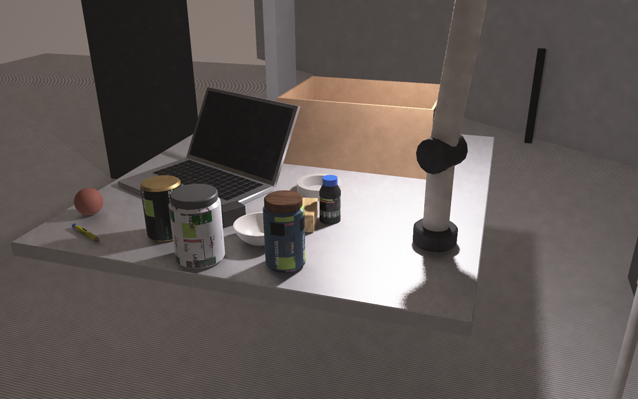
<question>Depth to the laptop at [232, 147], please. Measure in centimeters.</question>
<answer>Approx. 138.9 cm.</answer>
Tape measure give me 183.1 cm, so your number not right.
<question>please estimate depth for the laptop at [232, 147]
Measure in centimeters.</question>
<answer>183.1 cm.</answer>
